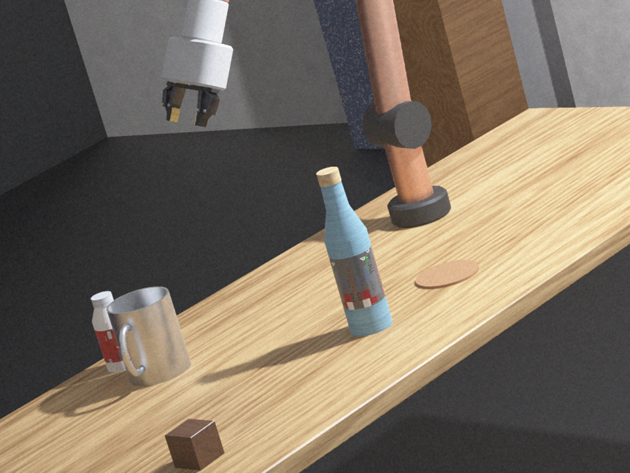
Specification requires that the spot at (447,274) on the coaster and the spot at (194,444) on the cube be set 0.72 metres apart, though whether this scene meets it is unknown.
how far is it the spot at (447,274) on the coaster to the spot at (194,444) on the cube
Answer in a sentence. The direct distance between the spot at (447,274) on the coaster and the spot at (194,444) on the cube works out to 0.57 metres.
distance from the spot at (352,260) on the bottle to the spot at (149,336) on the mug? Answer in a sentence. Going straight from the spot at (352,260) on the bottle to the spot at (149,336) on the mug covers 0.3 metres.
